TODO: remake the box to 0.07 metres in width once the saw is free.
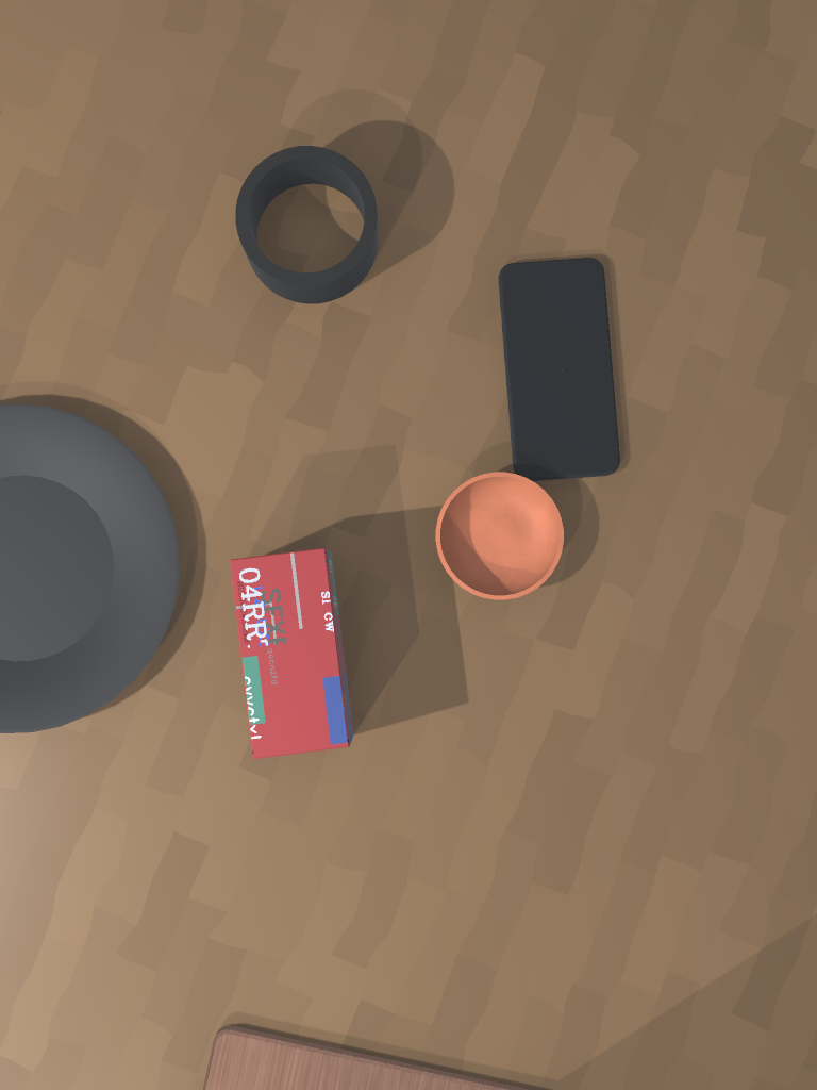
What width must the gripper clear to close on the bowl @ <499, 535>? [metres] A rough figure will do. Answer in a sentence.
Edge to edge, the bowl @ <499, 535> spans 0.08 metres.
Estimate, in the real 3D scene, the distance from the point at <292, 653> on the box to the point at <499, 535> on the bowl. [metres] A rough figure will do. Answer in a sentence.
Measured in 3D, the distance from the point at <292, 653> on the box to the point at <499, 535> on the bowl is 0.17 metres.
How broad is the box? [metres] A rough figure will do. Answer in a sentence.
In reality, the box is 0.06 metres wide.
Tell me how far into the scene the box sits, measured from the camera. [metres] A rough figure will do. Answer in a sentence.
In camera coordinates, the box has a depth of 0.76 metres.
